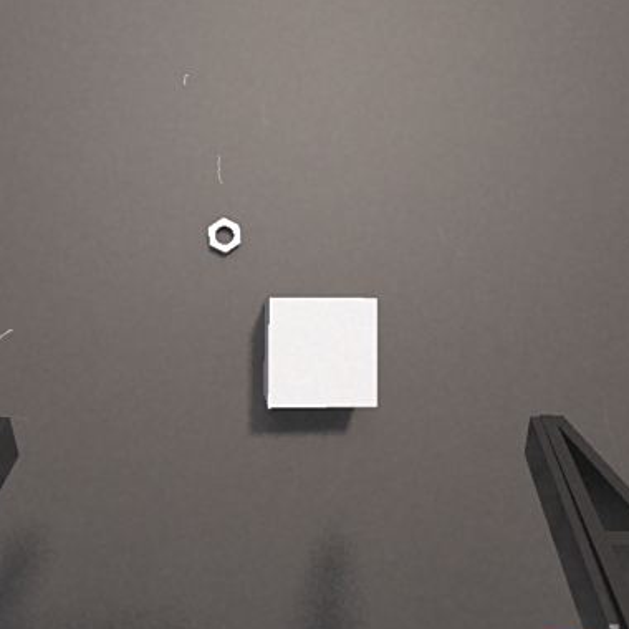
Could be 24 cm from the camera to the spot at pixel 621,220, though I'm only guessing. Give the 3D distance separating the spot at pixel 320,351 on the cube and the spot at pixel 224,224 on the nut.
6 cm
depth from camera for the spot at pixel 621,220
26 cm
